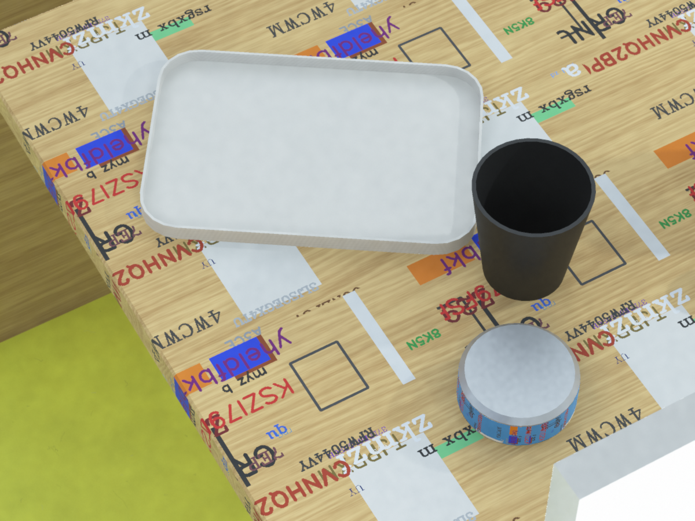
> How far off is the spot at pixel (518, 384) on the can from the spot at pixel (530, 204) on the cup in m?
0.16 meters
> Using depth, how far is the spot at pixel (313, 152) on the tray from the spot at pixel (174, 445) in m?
0.8 meters
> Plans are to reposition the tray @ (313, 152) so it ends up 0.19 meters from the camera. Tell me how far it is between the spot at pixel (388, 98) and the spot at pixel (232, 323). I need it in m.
0.24 meters
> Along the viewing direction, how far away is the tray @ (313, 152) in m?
1.72 meters
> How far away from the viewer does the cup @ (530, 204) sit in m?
1.65 meters
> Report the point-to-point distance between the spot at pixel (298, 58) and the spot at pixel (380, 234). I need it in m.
0.17 meters
